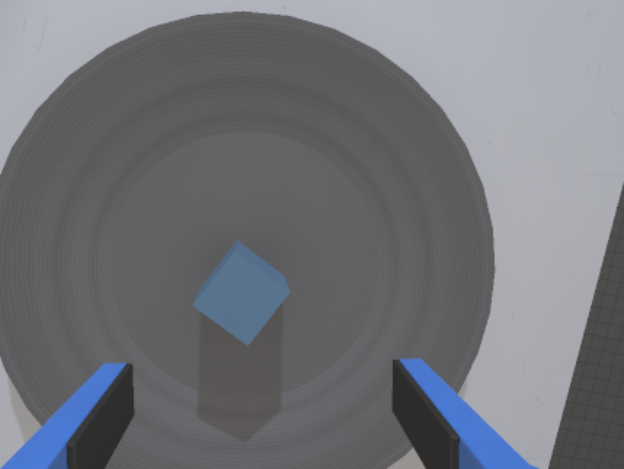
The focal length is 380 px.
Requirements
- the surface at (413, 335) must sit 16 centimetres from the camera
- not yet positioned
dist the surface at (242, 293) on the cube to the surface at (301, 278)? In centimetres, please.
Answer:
approximately 4 centimetres
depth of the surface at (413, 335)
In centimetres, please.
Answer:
approximately 22 centimetres
